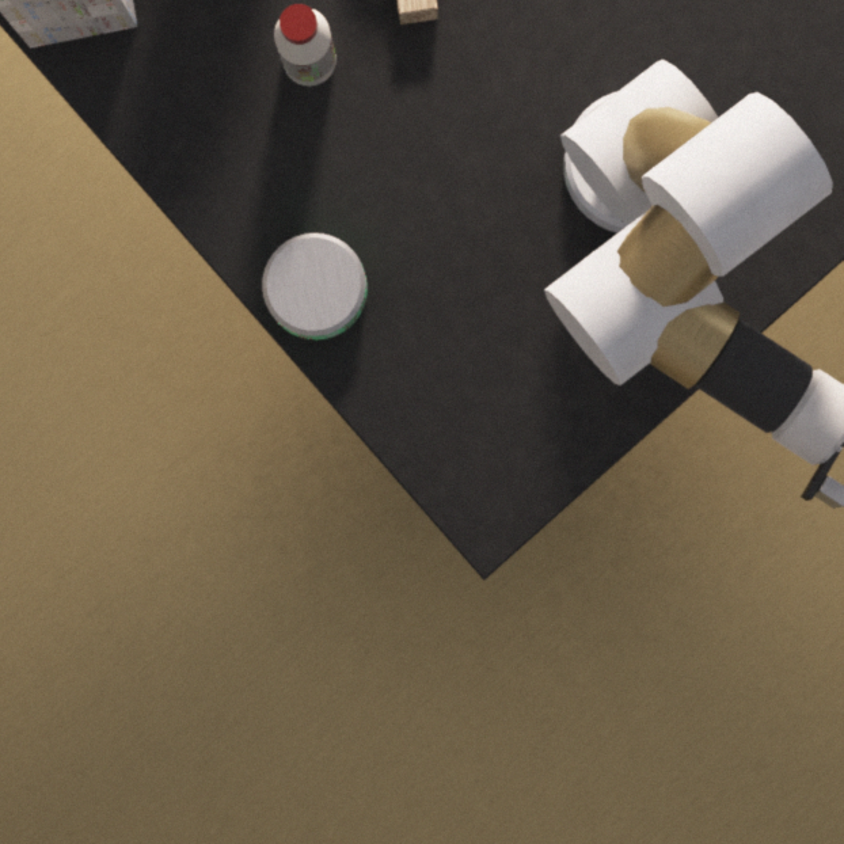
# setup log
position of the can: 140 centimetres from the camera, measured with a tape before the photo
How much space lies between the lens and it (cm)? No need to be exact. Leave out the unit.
140
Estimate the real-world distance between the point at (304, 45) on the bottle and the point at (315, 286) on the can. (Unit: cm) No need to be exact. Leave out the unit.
18
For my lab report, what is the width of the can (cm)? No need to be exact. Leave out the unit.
7
